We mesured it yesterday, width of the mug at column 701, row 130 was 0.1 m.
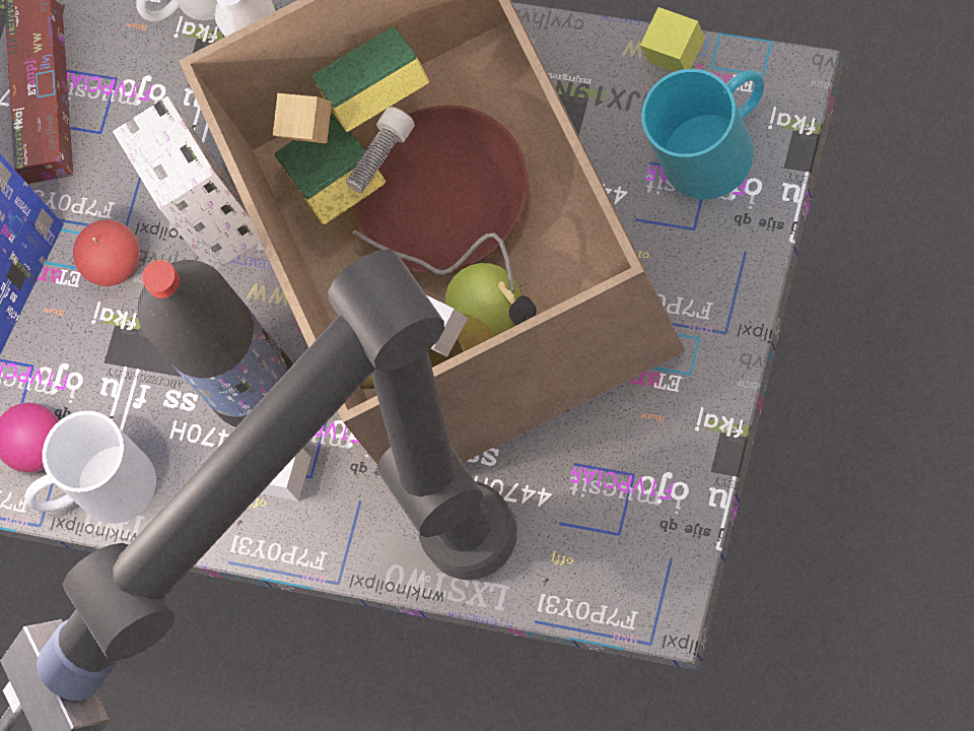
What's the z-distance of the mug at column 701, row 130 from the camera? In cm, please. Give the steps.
True span ≈ 10.0 cm (given)
Edge pixels: (645, 133), (747, 134)
Span in pixels = √((747 - 645)² + (134 - 133)²) = 102 px
Focal length ≈ 3970 px
Depth = focal length · true span / span in pixels = 3970 · 10.0 / 102 = 389.2 cm
